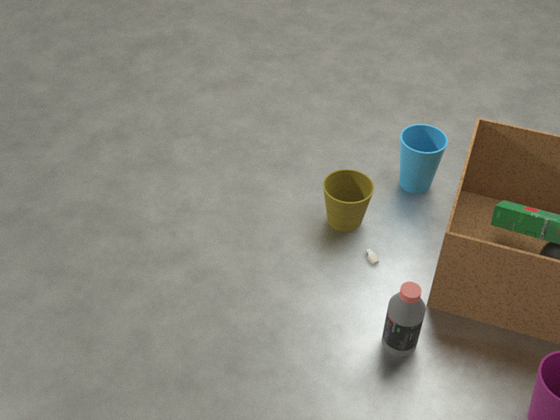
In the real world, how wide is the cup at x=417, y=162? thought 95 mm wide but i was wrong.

73 mm

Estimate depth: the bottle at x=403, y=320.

1029 mm

